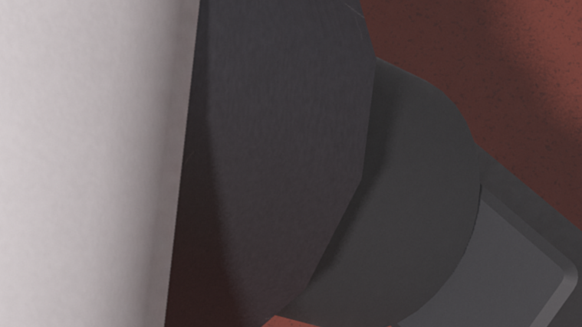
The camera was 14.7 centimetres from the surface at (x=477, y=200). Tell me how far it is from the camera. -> 14.7 centimetres, going by the figure you gave.
